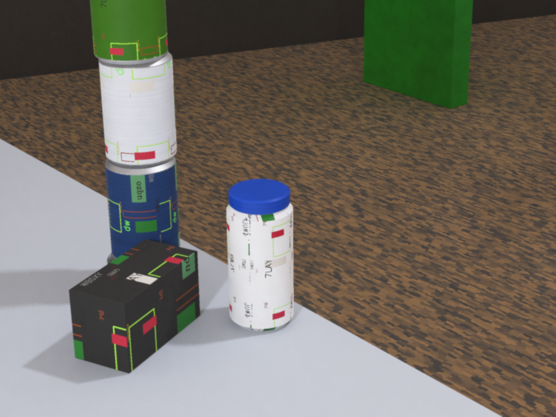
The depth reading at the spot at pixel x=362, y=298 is 2.81 meters.
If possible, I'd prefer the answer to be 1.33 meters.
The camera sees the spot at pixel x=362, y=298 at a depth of 2.81 meters.
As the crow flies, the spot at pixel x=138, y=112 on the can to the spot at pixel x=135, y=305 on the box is 0.2 meters.
